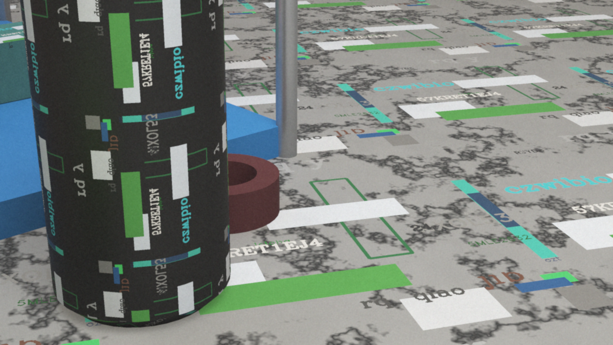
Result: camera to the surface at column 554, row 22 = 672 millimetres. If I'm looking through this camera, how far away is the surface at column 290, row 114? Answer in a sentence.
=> It's 380 millimetres away.
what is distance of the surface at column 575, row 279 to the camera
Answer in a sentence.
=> The camera is 284 millimetres from the surface at column 575, row 279.
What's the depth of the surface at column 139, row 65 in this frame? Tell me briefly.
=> 221 millimetres from the camera.
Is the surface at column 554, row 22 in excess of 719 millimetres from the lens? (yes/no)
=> No
